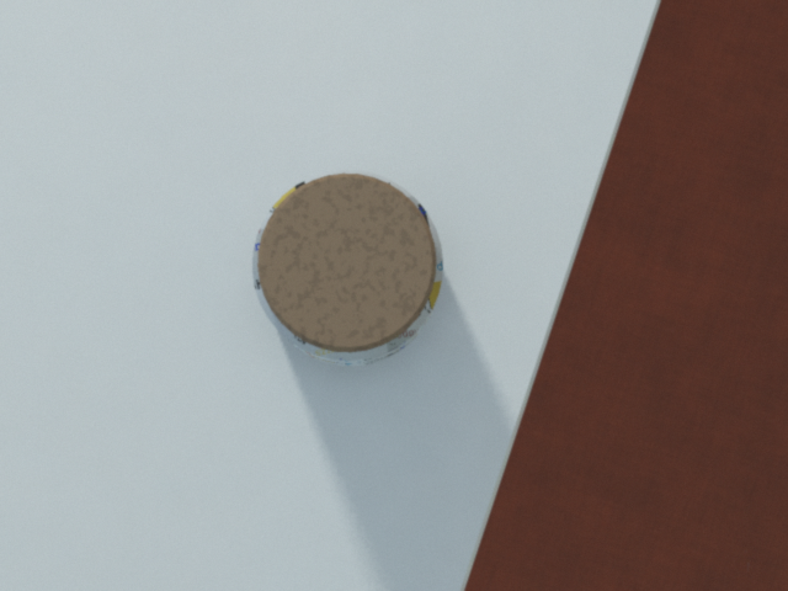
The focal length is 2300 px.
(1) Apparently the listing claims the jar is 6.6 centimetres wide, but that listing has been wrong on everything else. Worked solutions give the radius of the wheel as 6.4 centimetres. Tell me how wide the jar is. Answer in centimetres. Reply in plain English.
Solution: Measured across, the jar comes to 8.7 centimetres.
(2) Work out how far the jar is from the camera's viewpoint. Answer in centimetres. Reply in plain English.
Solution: The jar sits 102.6 centimetres from the camera.
